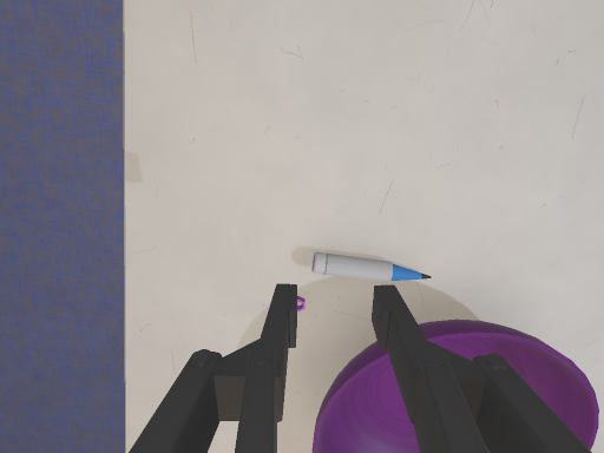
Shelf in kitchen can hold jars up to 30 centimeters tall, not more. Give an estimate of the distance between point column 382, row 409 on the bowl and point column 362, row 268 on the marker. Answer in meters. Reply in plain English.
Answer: I'd say 0.146 m.
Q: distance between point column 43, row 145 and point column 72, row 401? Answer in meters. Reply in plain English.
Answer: Around 1.083 m, point to point.
